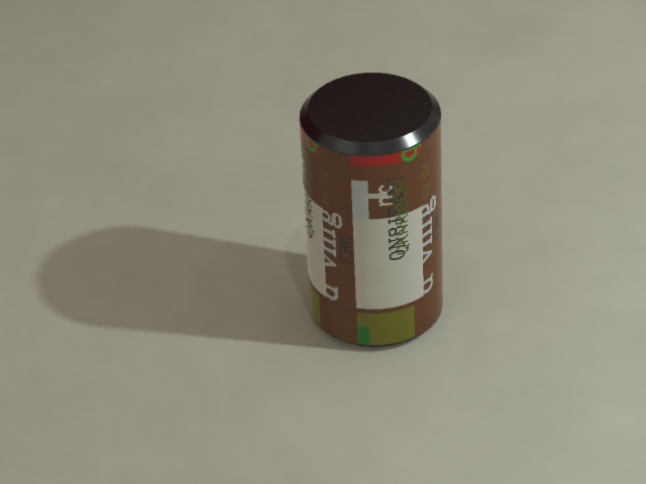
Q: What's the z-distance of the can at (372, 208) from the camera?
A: ~1043 mm
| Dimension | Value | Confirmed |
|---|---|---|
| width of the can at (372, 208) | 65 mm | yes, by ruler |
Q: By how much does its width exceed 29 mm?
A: 36 mm
